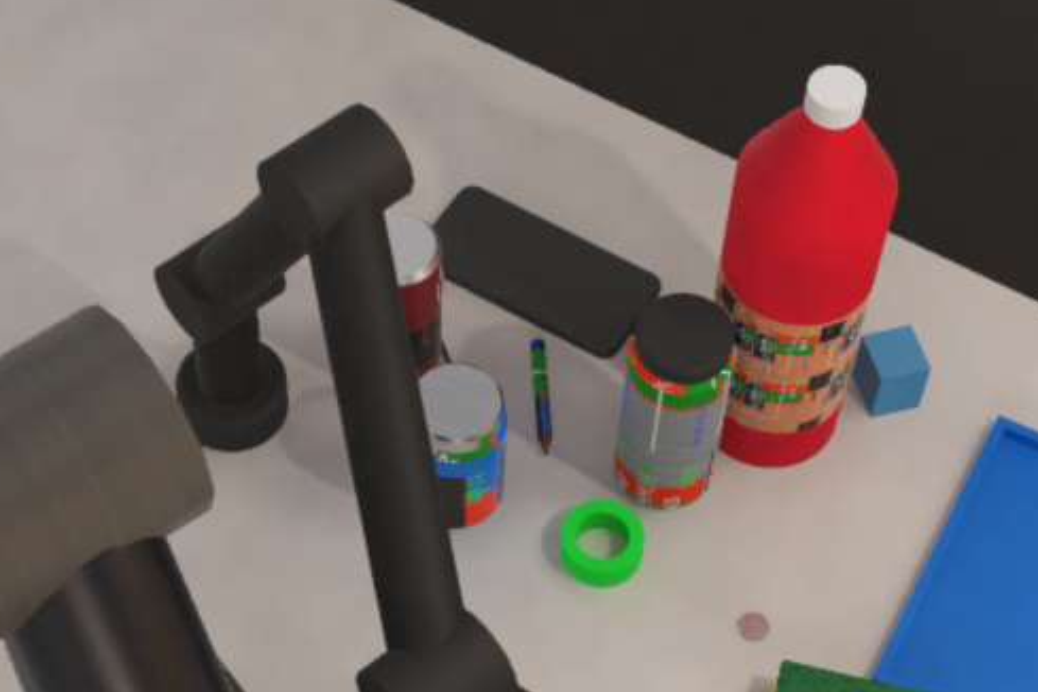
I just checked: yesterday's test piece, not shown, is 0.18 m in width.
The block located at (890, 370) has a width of 0.05 m.
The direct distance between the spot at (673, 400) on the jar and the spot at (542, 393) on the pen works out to 0.16 m.
